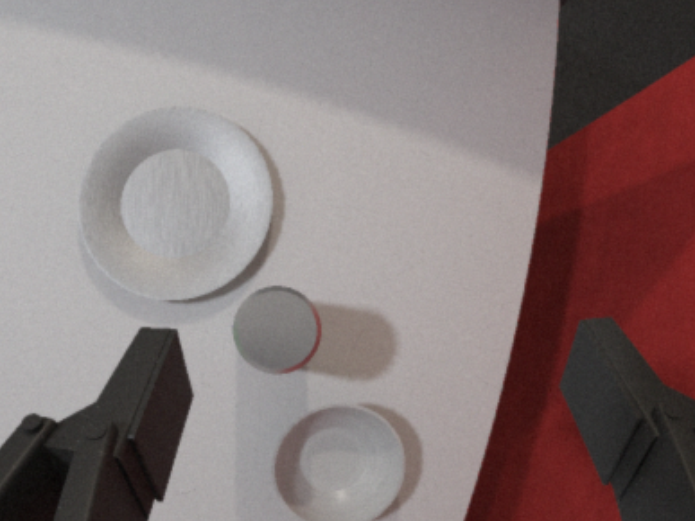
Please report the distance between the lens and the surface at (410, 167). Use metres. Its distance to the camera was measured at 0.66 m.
Measured from the camera, the surface at (410, 167) is 0.66 m away.

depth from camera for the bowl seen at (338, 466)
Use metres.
Along the camera's viewing axis, the bowl seen at (338, 466) is 0.586 m out.

